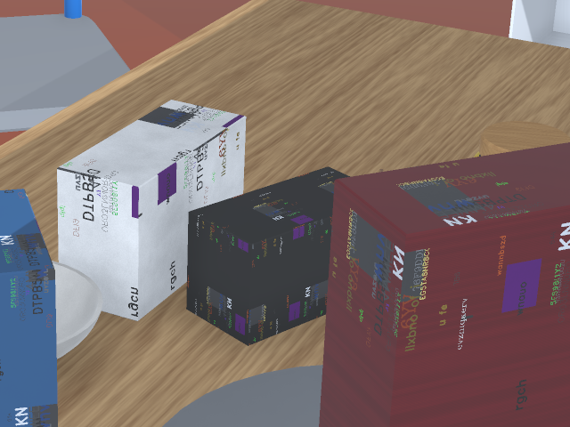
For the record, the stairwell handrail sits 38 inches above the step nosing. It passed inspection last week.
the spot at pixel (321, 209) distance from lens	42 inches.
